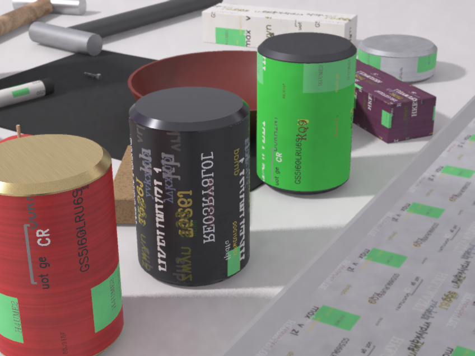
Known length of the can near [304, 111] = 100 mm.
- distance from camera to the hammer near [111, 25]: 845 mm
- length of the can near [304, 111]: 100 mm
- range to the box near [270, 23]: 793 mm
